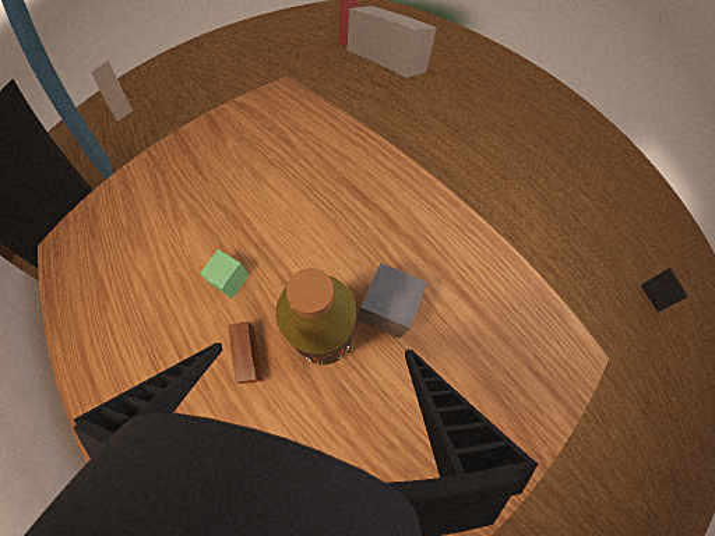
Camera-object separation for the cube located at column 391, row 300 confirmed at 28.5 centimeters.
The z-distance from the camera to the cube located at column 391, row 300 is 28.5 centimeters.
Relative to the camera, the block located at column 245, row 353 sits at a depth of 27.6 centimeters.
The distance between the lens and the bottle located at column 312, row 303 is 17.3 centimeters.
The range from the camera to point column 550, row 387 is 30 centimeters.
